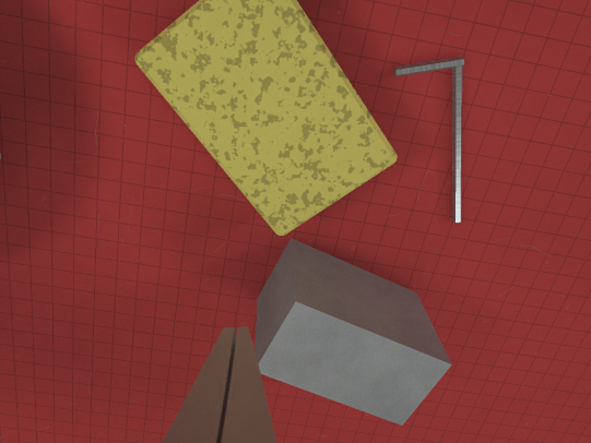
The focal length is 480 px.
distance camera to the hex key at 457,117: 9.2 inches
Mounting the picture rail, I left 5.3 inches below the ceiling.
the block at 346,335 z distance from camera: 8.5 inches
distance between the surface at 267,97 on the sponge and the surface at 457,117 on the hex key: 3.7 inches
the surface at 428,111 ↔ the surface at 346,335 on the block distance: 4.5 inches
